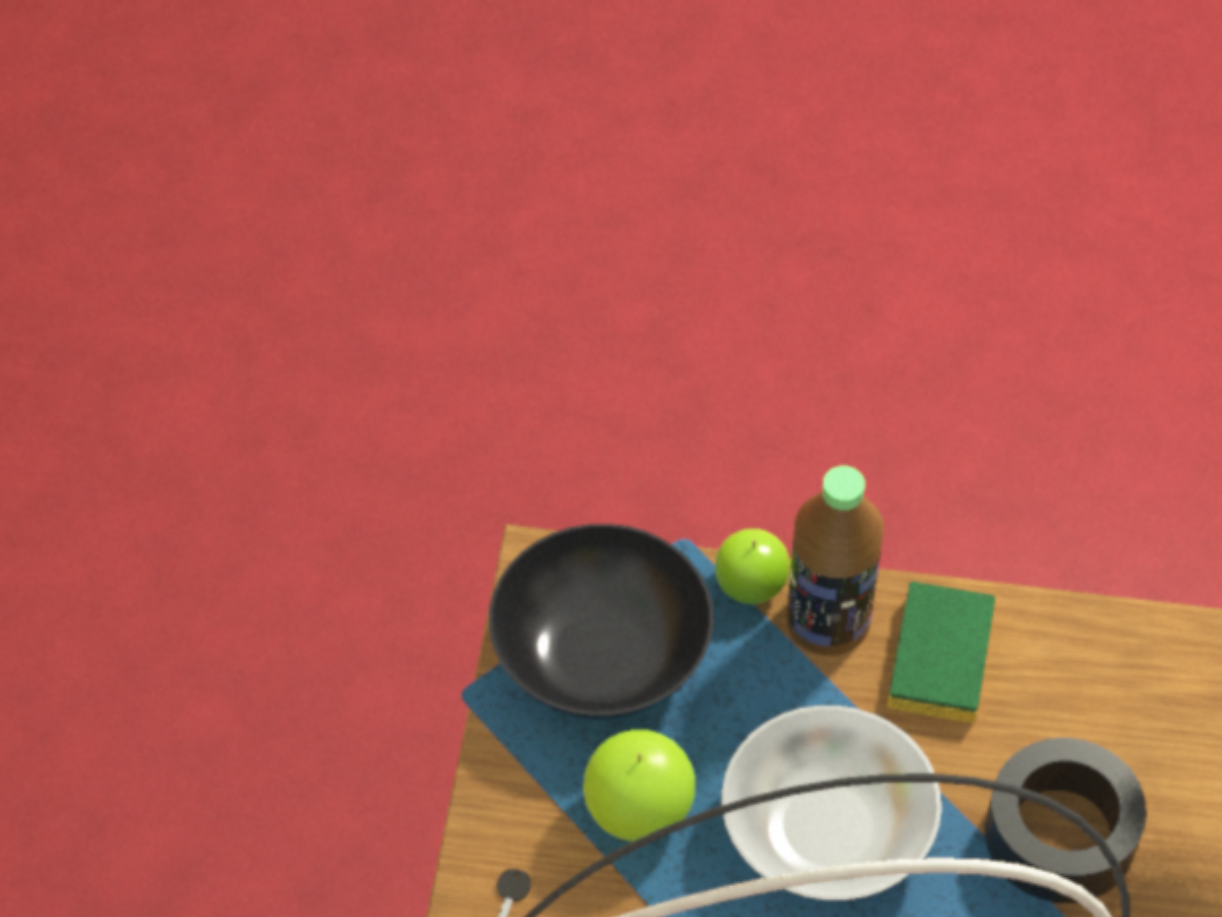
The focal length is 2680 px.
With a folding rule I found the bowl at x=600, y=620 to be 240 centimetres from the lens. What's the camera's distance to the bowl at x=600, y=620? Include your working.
Distance from the camera ≈ 240.0 cm (from the question)
Answer: 240.0 cm
